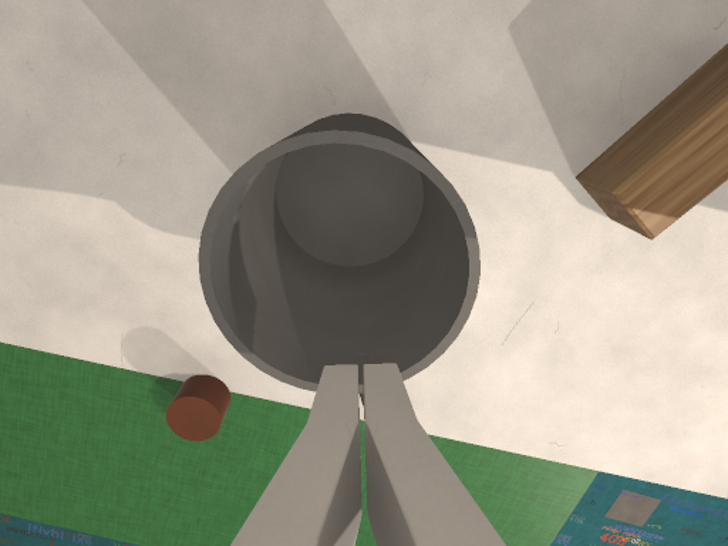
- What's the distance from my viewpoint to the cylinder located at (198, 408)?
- 244 millimetres.
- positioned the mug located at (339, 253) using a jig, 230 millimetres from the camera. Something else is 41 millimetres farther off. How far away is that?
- 271 millimetres.
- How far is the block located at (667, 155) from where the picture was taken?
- 180 millimetres.
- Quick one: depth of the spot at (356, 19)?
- 197 millimetres.
